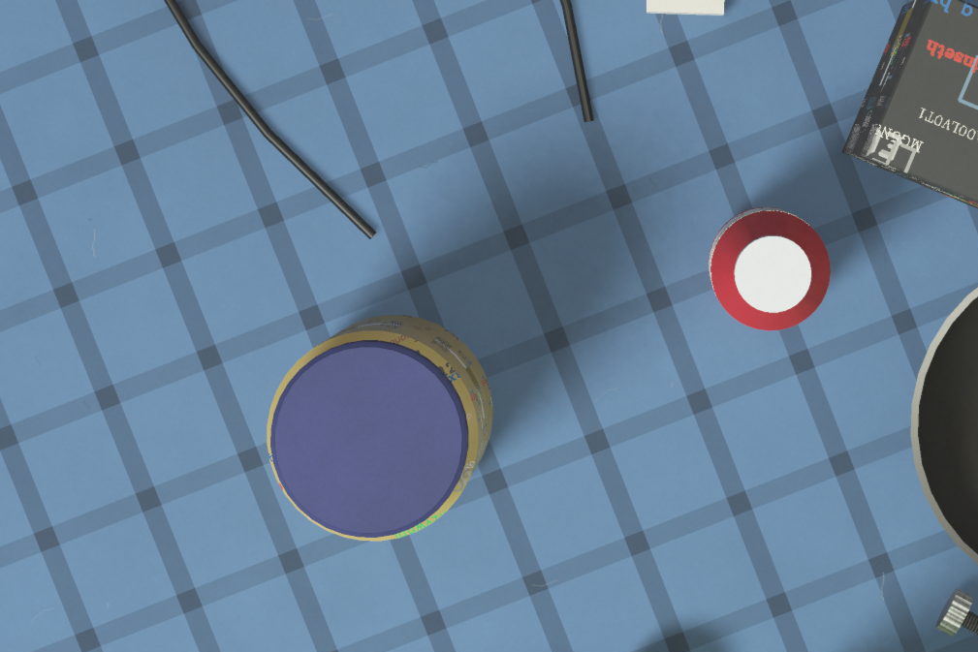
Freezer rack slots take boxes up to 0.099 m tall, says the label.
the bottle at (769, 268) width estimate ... 0.05 m
